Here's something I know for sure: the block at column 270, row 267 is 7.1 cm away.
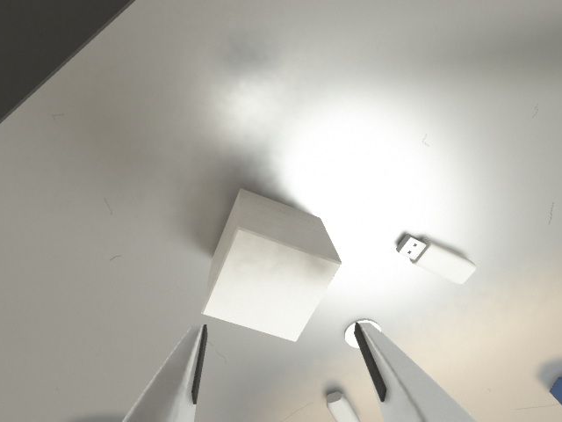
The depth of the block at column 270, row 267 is 7.1 cm.
